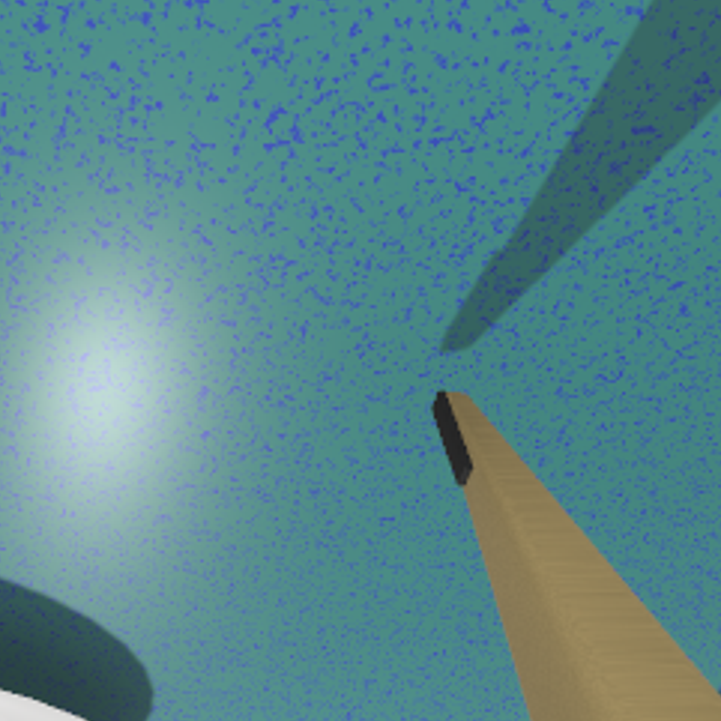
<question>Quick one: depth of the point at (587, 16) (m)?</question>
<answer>0.098 m</answer>
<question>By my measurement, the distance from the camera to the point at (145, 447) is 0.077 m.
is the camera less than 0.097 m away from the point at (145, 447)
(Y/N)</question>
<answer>Y</answer>
